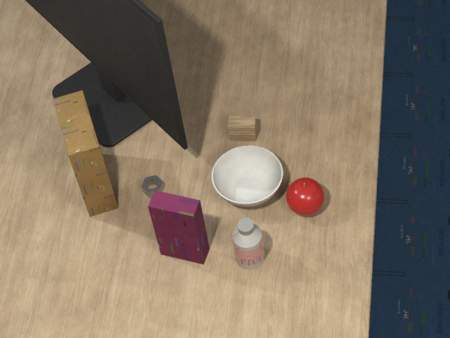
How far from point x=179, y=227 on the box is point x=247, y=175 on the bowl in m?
0.25 m
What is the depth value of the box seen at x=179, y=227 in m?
2.04 m
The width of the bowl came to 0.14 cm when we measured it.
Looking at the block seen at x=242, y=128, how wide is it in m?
0.06 m
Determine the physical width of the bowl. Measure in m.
0.14 cm can't be right. It looks like about 0.14 m.
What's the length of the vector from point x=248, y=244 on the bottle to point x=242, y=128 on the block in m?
0.31 m
